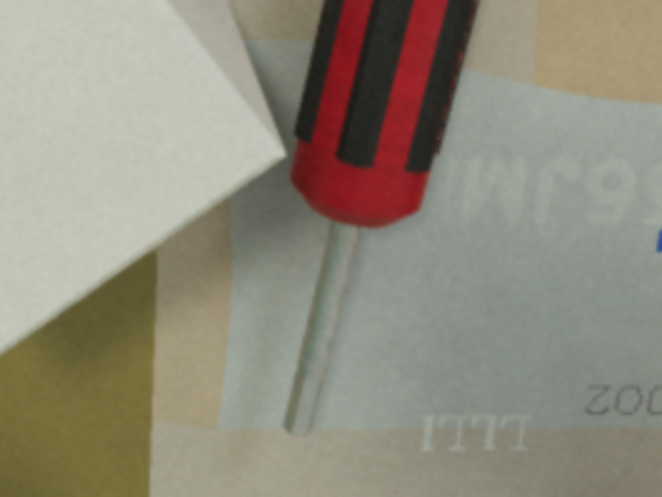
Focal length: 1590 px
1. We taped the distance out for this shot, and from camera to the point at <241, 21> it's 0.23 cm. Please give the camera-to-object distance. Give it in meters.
That 0.23 cm doesn't fit this picture. I'd estimate 0.225 m.
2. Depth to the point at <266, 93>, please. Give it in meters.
I'd say 0.231 m.
